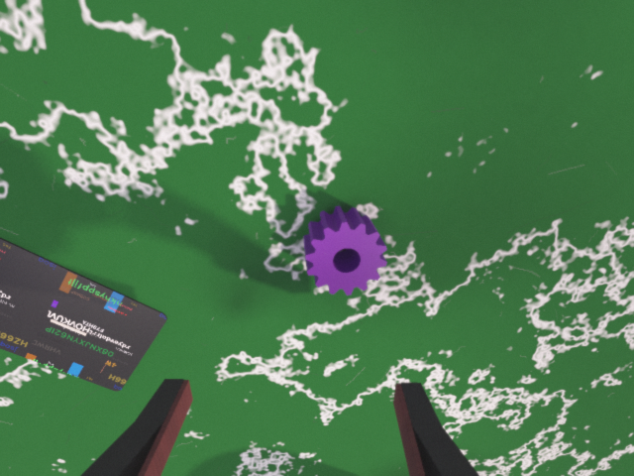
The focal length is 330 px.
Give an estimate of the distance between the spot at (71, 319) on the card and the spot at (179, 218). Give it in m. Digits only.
0.069
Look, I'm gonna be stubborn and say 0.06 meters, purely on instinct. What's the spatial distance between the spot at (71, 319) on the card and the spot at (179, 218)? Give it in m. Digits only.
0.069
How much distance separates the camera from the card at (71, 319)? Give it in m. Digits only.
0.143
